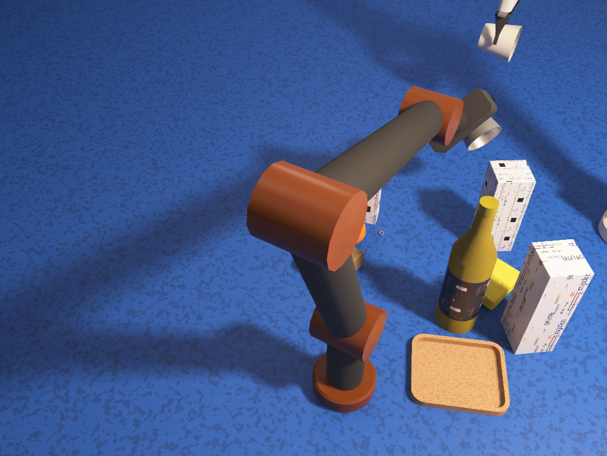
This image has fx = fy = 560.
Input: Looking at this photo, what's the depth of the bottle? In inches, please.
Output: 36.8 inches.
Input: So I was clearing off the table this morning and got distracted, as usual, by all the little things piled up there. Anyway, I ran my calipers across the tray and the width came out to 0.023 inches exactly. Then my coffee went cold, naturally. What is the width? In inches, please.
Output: 0.023 inches can't be right. It looks like about 6.5 inches.
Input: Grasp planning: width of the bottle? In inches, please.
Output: 2.9 inches.
